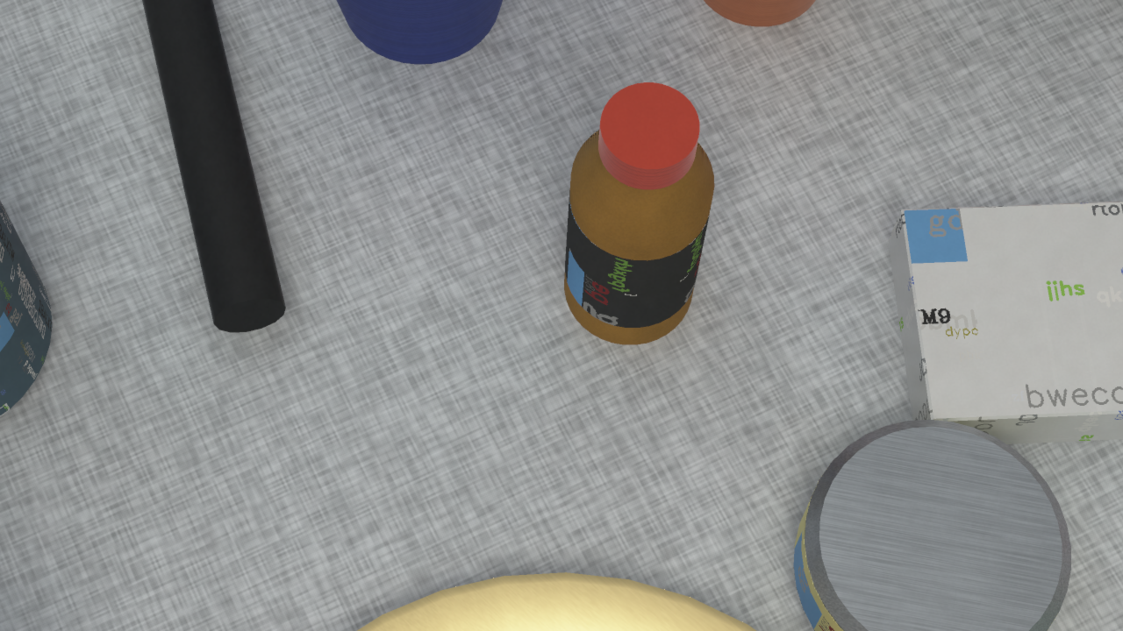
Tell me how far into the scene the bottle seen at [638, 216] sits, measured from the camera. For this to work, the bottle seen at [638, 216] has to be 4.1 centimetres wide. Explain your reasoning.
Physical span ≈ 4.4 cm
Opposite edges: (569, 200), (706, 226)
Span in the image = sqrt((706 - 569)^2 + (226 - 200)^2) = 139 px
Focal length ≈ 1950 px
Distance = focal length * physical span / span in the image = 1950 * 4.4 / 139 = 61.7 cm
